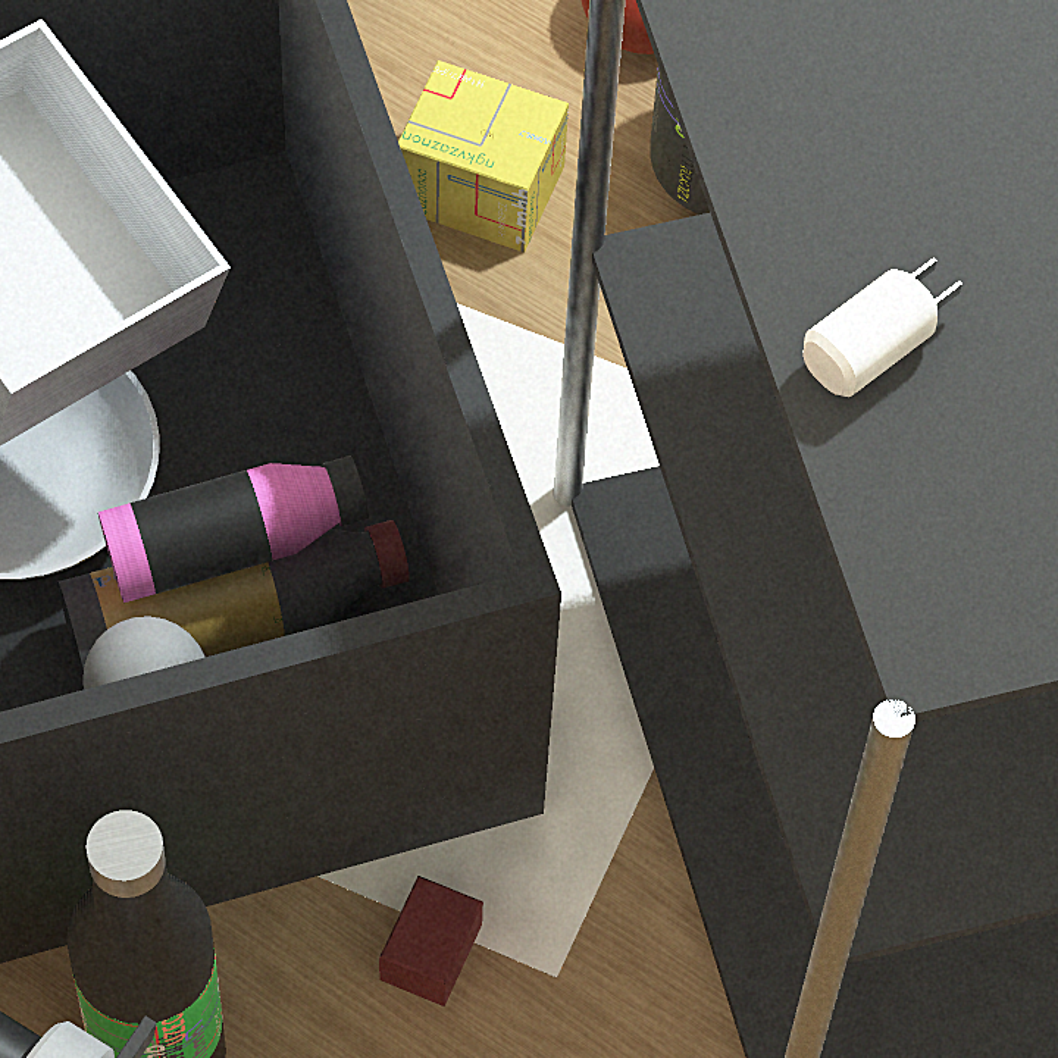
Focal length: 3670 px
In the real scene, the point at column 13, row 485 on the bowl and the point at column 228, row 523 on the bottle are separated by 0.16 meters, point to point.
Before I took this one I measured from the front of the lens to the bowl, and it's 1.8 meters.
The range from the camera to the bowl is 1.8 meters.
